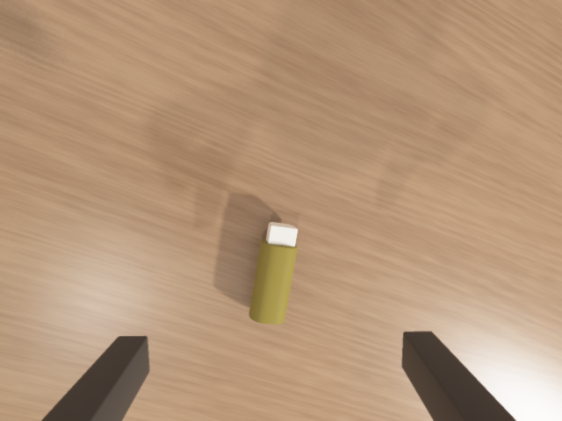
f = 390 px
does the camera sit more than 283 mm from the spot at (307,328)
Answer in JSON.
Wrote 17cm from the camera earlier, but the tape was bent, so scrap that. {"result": false}
